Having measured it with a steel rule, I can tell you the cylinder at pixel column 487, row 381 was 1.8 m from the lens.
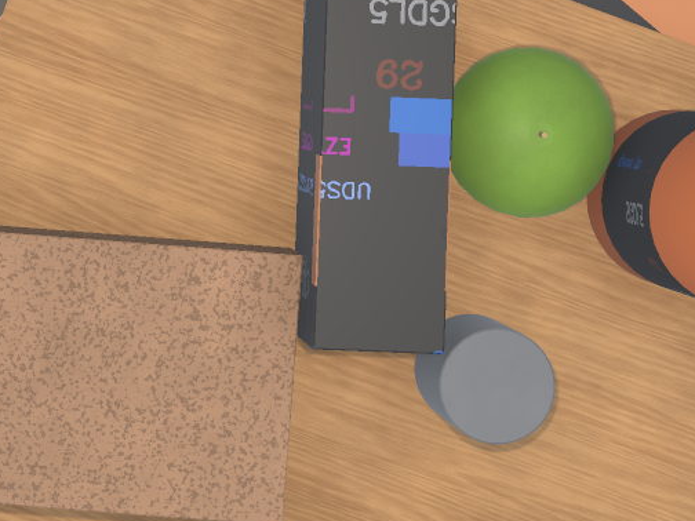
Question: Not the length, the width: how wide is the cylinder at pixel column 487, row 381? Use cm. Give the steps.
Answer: Distance ~ 180.0 cm, as given
Edge pixels: (444, 346), (542, 420)
Size in pixels = sqrt((542 - 444)**2 + (420 - 346)**2) = 123 px
Focal length ~ 3470 px
Physical size = distance * size in pixels / focal length = 180.0 * 123 / 3470 = 6.4 cm
